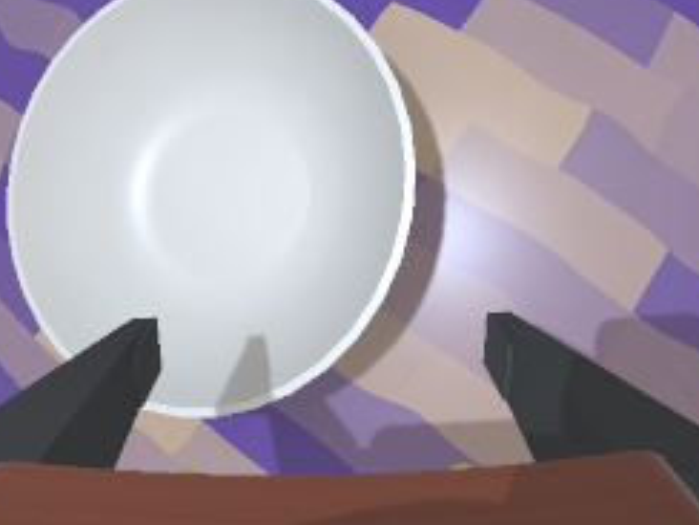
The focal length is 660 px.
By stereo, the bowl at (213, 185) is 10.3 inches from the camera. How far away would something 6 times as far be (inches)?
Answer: 61.8 inches
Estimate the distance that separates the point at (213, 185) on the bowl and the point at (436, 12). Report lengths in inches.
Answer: 4.4 inches
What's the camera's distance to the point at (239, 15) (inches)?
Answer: 9.3 inches
